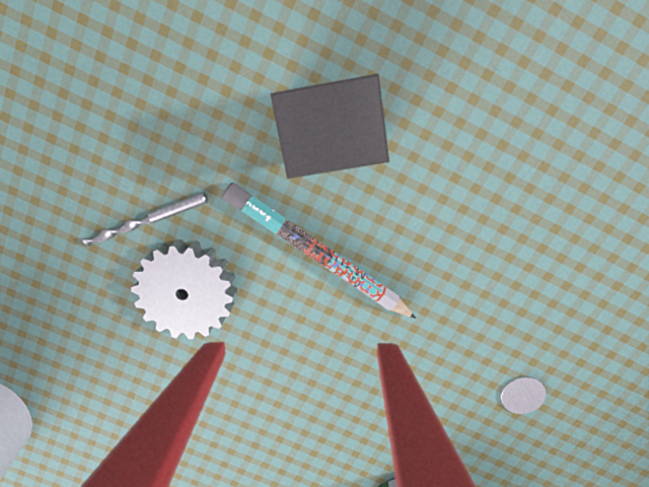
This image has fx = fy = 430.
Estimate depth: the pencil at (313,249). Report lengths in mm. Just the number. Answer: 224
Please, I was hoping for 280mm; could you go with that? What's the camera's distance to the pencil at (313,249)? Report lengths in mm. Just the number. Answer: 224
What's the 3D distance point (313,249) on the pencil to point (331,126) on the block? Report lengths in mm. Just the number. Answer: 76
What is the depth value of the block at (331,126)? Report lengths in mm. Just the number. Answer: 165
